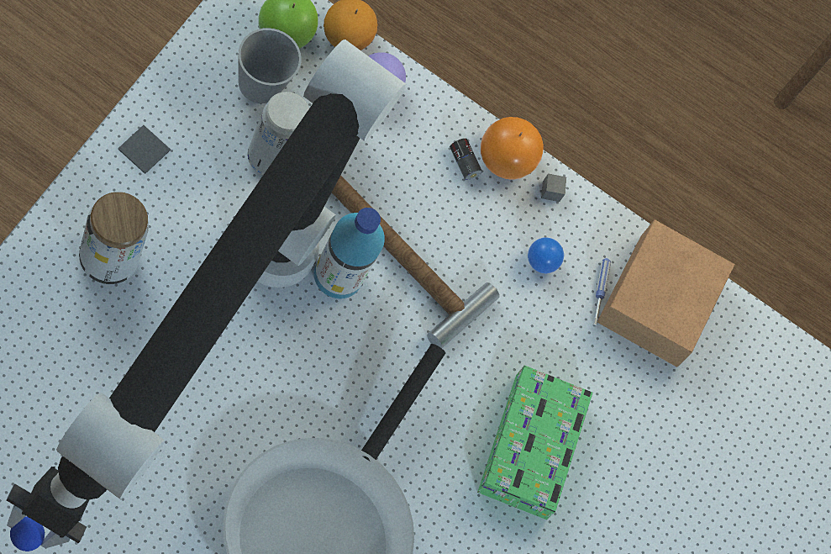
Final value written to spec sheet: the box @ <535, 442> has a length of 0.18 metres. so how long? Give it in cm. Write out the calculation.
Actual size ≈ 18.0 cm (as stated)
Answer: 18.0 cm
